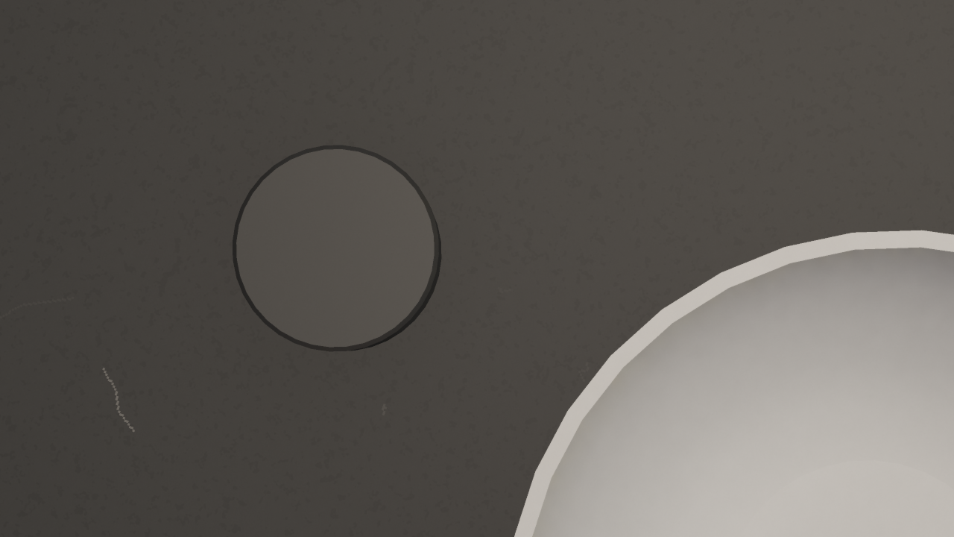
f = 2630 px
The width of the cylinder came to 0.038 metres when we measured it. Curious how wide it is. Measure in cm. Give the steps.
Actual span ≈ 3.8 cm (given)
Answer: 3.8 cm
